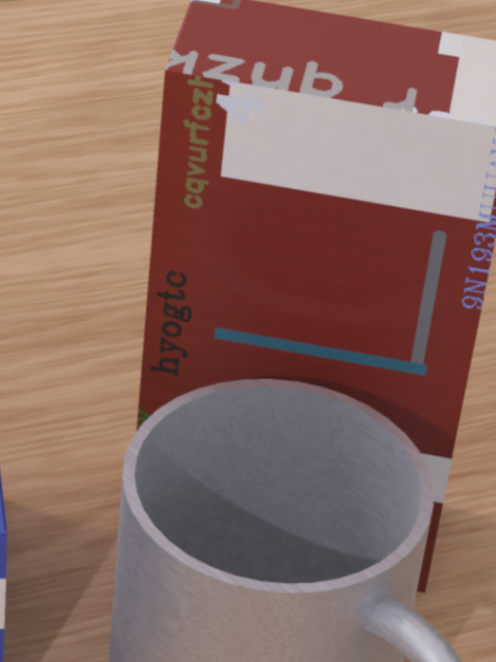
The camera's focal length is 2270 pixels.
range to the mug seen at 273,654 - 55 cm
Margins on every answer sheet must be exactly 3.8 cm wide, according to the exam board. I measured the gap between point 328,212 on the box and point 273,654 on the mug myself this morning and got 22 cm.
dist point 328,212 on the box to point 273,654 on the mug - 22 cm
